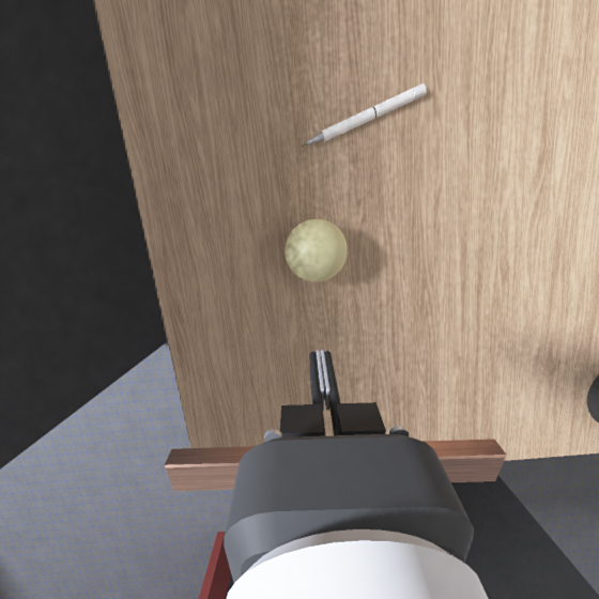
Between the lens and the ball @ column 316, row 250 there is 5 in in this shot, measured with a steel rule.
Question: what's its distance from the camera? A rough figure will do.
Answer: The distance from the camera to the ball @ column 316, row 250 is 5 in.

